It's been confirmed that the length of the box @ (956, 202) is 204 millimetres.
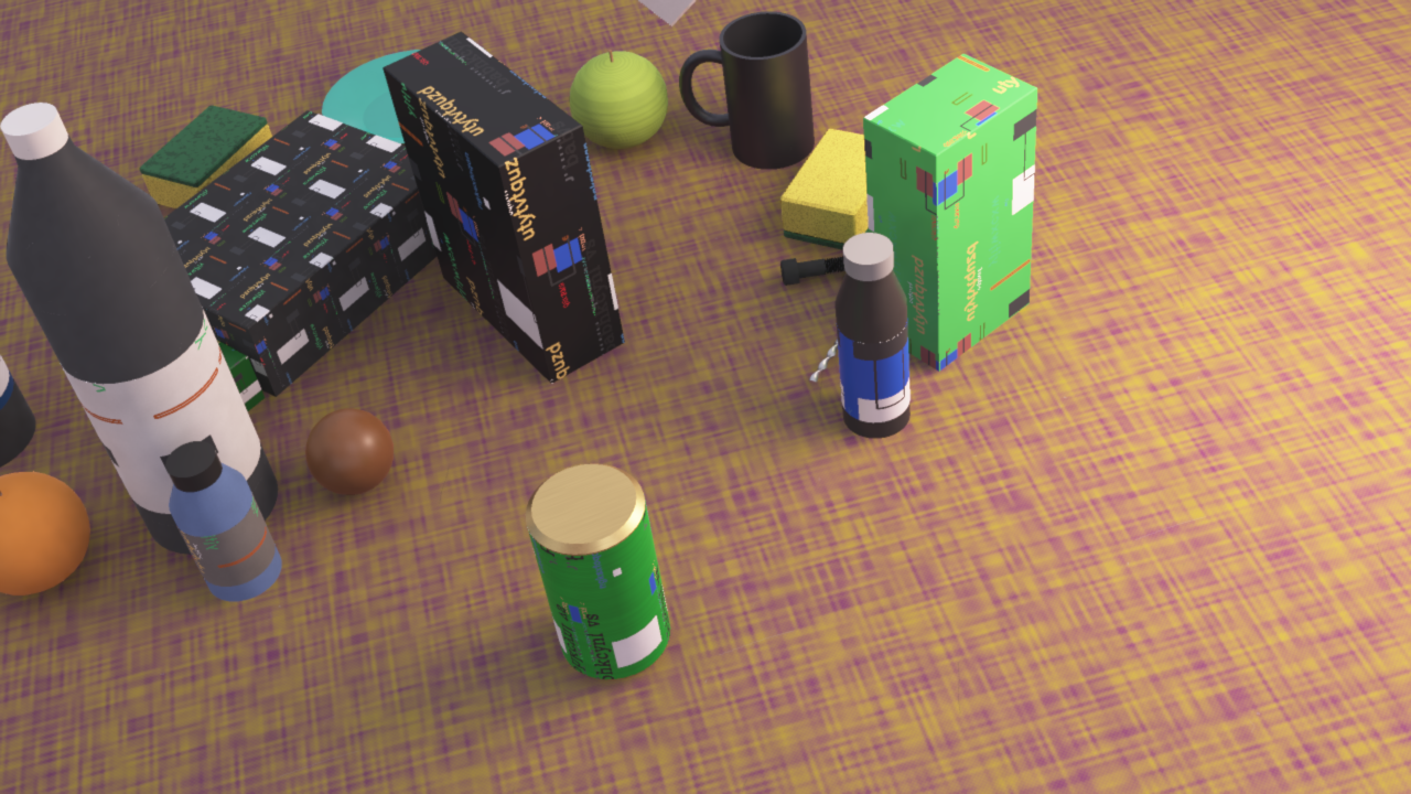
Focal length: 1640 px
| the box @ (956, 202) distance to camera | 1024 millimetres |
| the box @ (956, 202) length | 204 millimetres |
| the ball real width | 55 millimetres |
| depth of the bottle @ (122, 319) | 930 millimetres |
